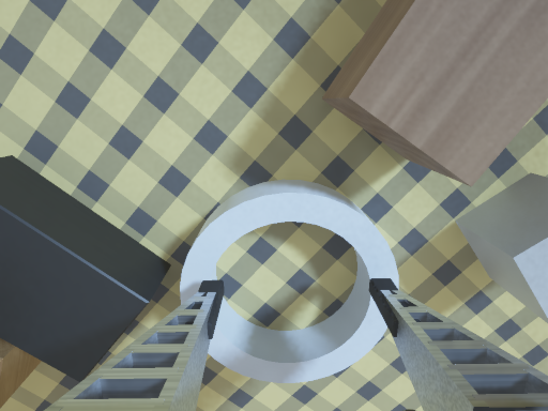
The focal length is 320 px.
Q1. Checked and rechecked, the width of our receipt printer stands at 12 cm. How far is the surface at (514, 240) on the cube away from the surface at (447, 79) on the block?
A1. About 7.9 cm.

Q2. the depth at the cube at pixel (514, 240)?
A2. About 13.3 cm.

